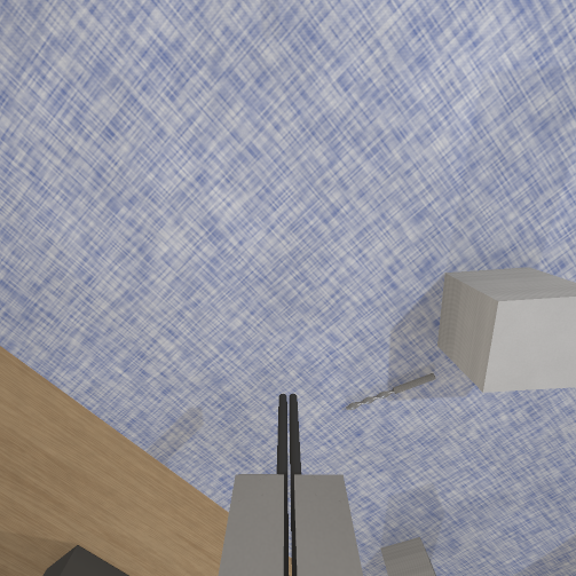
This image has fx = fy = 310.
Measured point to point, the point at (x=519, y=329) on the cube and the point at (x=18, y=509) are 194.9 cm apart.
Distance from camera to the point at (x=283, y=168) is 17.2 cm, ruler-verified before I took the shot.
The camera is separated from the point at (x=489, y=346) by 15.3 cm.
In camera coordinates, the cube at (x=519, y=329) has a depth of 15 cm.
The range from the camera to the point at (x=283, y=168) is 17.2 cm.
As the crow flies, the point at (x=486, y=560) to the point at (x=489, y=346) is 25.4 cm.
